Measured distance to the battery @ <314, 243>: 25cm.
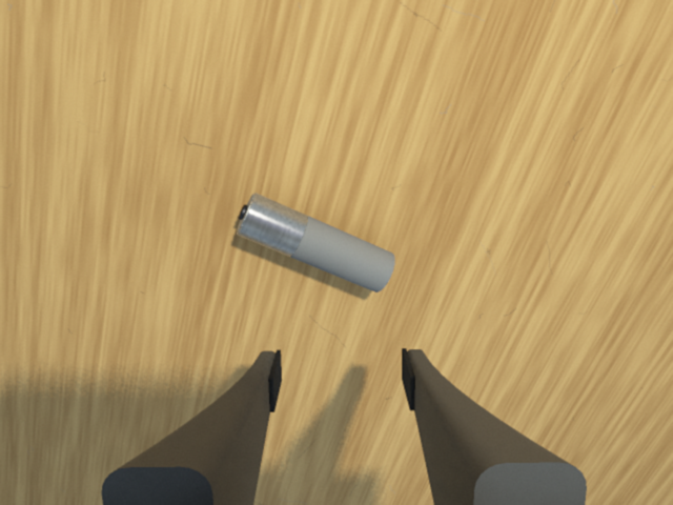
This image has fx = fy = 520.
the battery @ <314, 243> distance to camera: 25cm
